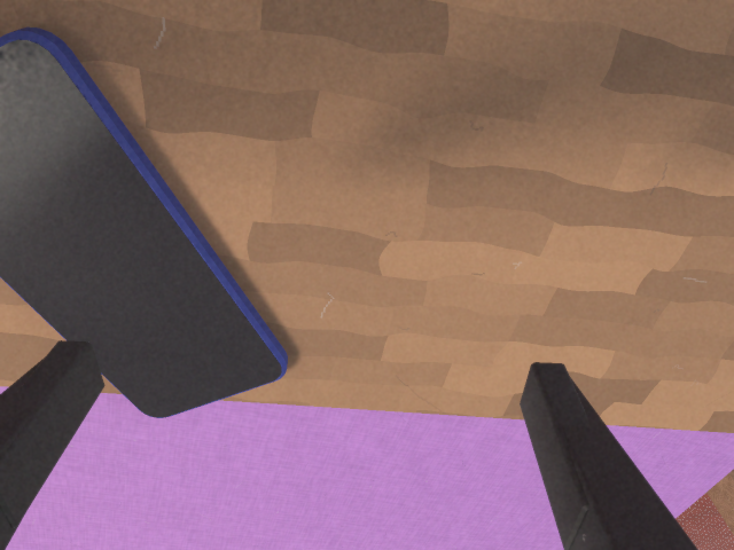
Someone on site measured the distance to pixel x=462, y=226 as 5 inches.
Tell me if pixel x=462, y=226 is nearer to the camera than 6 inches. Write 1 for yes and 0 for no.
1

